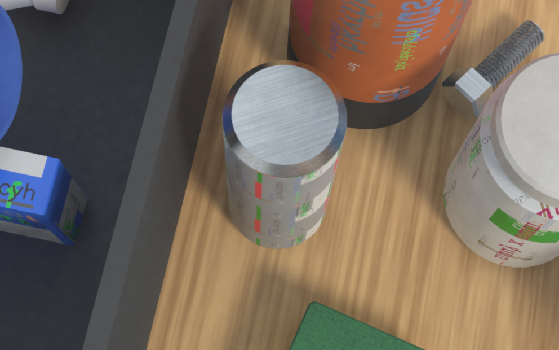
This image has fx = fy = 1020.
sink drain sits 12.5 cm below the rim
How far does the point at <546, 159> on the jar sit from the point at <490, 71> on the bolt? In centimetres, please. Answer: 13.1 centimeters
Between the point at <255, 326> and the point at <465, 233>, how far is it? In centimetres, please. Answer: 12 centimeters
